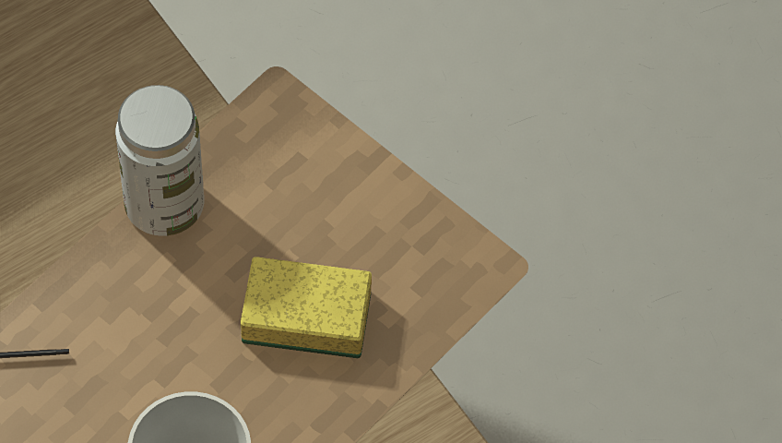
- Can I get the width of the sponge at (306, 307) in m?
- 0.07 m
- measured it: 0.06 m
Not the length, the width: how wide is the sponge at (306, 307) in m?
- 0.06 m
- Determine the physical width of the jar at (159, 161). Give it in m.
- 0.06 m
